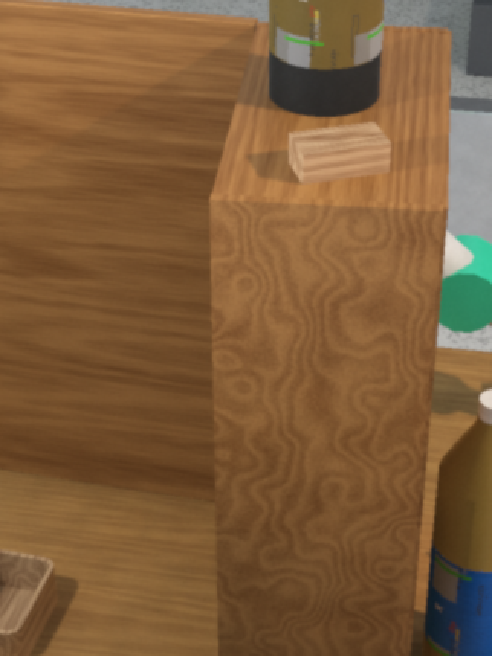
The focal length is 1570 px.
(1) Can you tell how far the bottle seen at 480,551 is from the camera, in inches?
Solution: The bottle seen at 480,551 has a depth from the camera of 53.9 in.
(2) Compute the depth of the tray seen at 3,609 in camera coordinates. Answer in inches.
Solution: The tray seen at 3,609 sits 61.4 in from the camera.
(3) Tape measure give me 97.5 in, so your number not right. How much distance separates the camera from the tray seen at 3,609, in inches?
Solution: In camera coordinates, the tray seen at 3,609 has a depth of 97.5 in.
